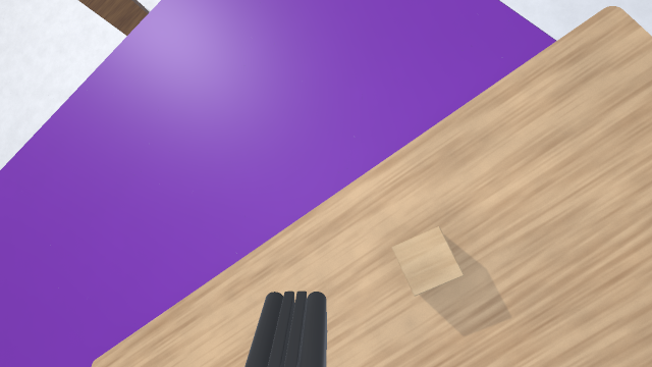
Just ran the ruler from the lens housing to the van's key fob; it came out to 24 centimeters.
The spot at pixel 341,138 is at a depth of 37 centimeters.
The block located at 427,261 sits 29 centimeters from the camera.
